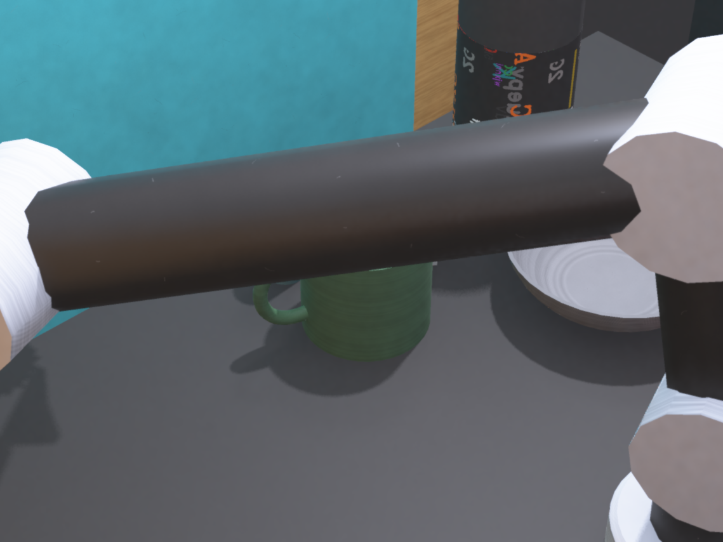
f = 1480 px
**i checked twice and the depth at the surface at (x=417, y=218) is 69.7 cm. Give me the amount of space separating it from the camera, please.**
I'll go with the given 69.7 cm.

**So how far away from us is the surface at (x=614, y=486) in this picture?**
92.6 cm.

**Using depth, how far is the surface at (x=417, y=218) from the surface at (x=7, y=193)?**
Straight line: 20.3 cm.

